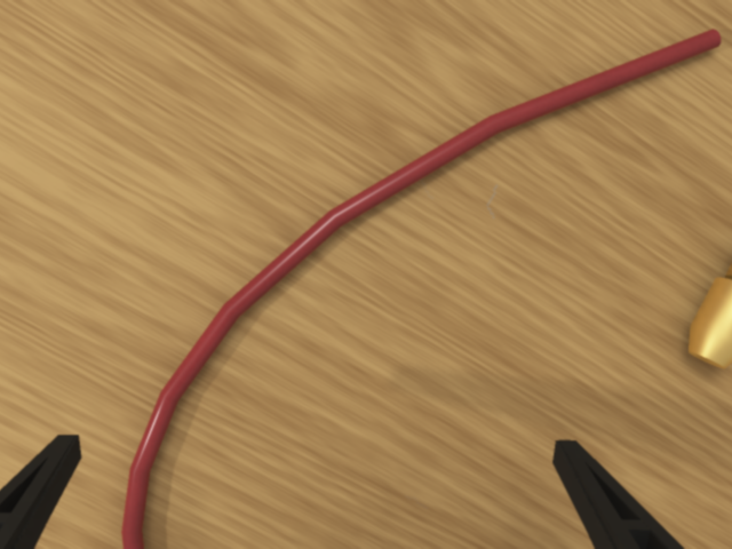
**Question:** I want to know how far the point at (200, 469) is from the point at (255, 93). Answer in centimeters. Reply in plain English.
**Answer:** That's roughly 10.3 cm.

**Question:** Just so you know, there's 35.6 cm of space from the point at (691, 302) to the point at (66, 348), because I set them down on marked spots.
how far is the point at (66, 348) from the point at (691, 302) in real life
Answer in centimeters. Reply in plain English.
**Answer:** I get 35.6 cm.

